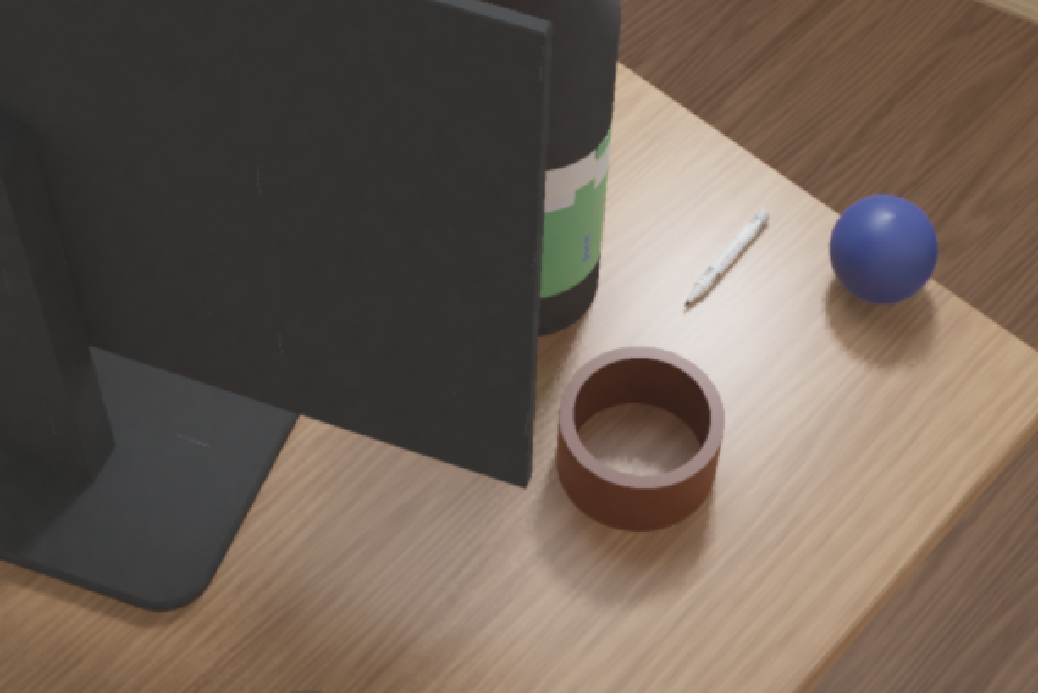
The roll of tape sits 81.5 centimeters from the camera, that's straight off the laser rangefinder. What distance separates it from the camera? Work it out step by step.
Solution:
Depth = 81.5 cm (as stated)
No estimate is needed, so the answer is 81.5 cm.
